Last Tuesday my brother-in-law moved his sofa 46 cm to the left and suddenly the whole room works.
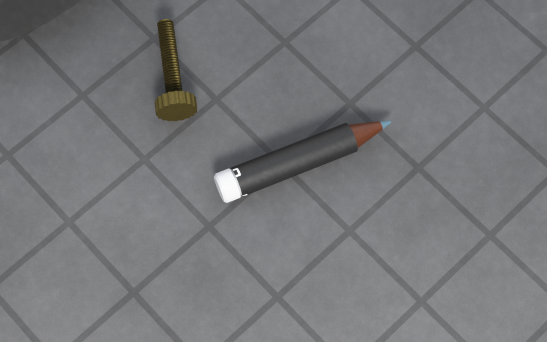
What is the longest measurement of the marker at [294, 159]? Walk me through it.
Depth ≈ 48.0 cm
Edge pixels: (217, 189), (390, 121)
Apparent size = √((390 − 217)² + (189 − 121)²) = 186 px
Focal length ≈ 1060 px
True size = depth × apparent size / focal length = 48.0 × 186 / 1060 = 8.4 cm
